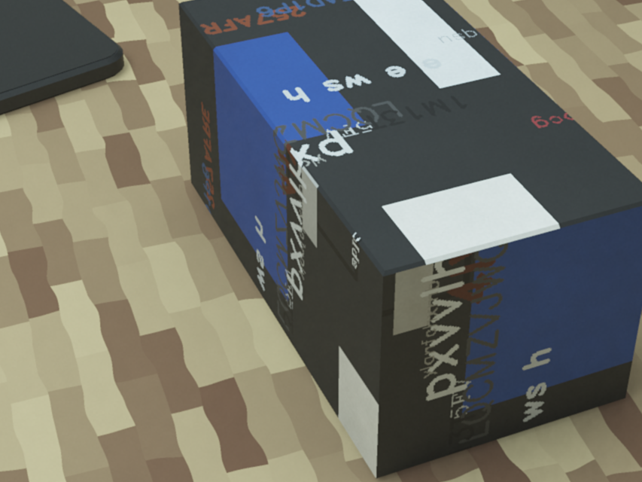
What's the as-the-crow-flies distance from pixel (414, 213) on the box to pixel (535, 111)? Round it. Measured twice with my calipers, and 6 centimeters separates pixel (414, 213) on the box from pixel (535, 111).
6 centimeters

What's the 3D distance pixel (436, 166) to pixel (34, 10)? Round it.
~26 centimeters

